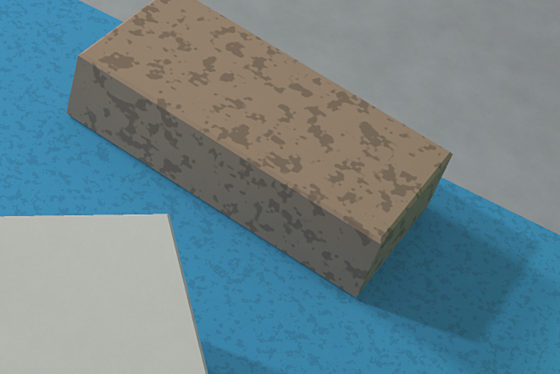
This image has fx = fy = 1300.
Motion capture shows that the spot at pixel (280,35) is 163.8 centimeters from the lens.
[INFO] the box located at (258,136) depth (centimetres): 29.1
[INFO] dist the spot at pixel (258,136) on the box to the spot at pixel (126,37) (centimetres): 4.1
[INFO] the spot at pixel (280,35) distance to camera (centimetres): 163.8
